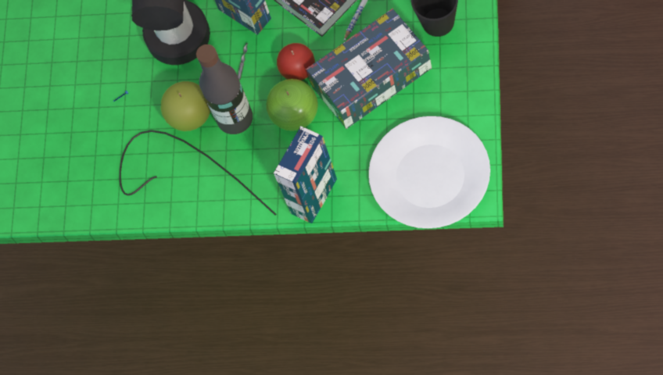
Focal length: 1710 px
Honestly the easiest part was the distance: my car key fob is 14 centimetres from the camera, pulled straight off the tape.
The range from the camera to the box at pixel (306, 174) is 254 centimetres.
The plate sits 267 centimetres from the camera.
